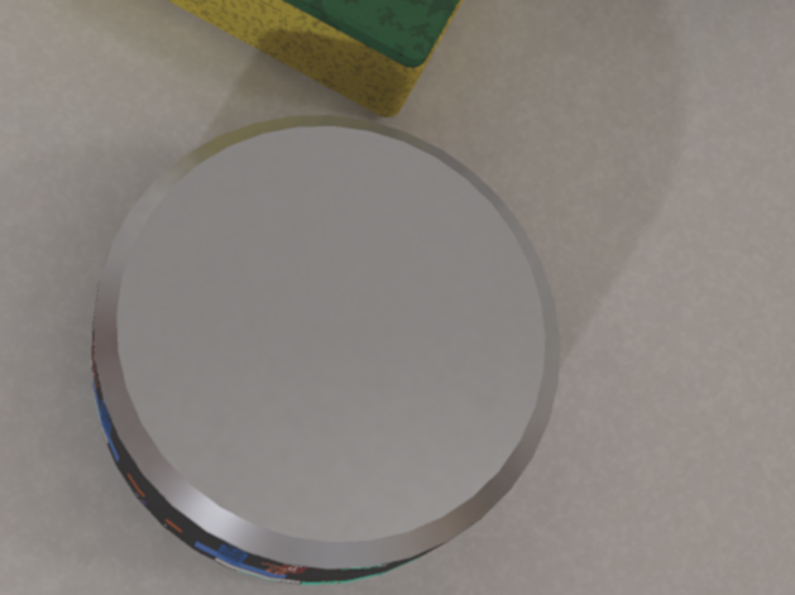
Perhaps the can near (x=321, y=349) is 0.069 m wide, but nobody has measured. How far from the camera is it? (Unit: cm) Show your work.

Physical size ~ 8.4 cm
Opposite edges: (92, 349), (559, 349)
Size in the image = 559 - 92 = 467 px
Focal length ~ 1500 px
Depth = focal length * physical size / size in the image = 1500 * 8.4 / 467 = 27.0 cm
